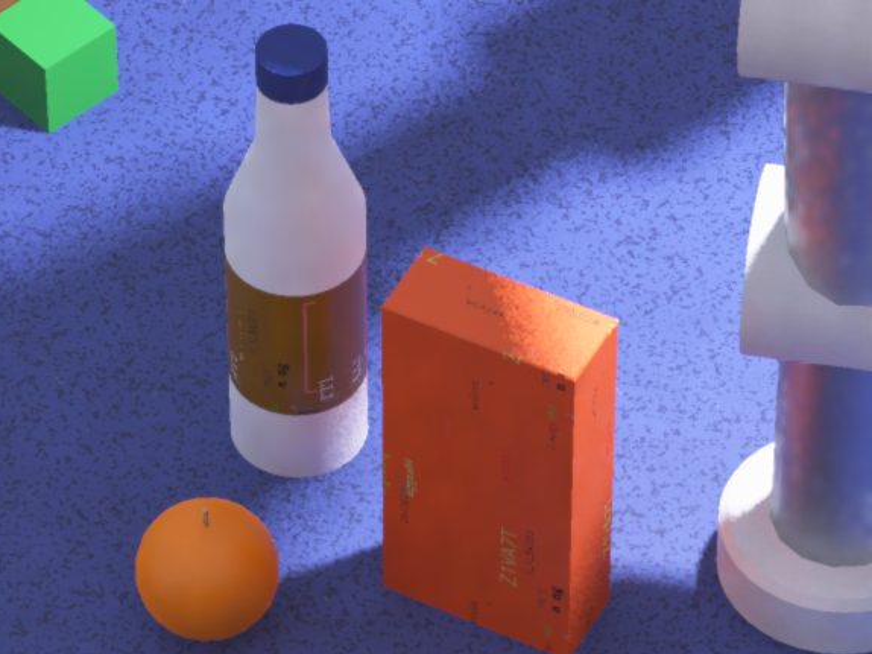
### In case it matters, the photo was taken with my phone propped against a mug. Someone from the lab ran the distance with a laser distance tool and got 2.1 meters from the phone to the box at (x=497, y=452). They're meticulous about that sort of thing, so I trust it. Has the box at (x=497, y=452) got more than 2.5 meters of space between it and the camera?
No

